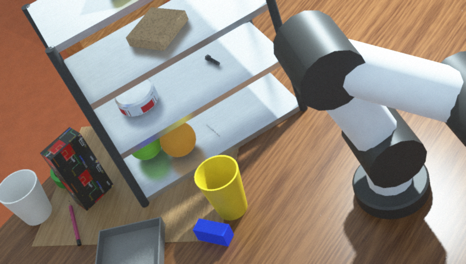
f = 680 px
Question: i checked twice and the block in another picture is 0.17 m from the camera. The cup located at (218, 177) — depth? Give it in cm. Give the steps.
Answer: True span ~ 7.5 cm
Edge pixels: (203, 193), (241, 183)
Span in pixels = sqrt((241 - 203)**2 + (193 - 183)**2) = 39 px
Distance = focal length * true span / span in pixels = 680 * 7.5 / 39 = 130.8 cm
